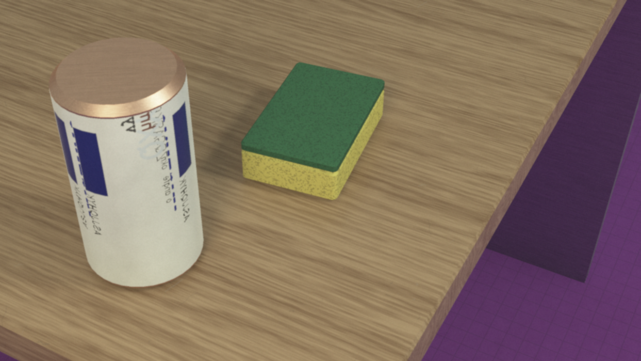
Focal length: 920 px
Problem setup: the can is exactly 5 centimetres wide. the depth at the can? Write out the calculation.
Physical size ≈ 5.0 cm (given)
Endpoints: (68, 176), (193, 148)
Size in the image = √((193 − 68)² + (176 − 148)²) = 128 px
Depth = focal length × physical size ÷ size in the image = 920 × 5.0 ÷ 128 = 35.9 cm
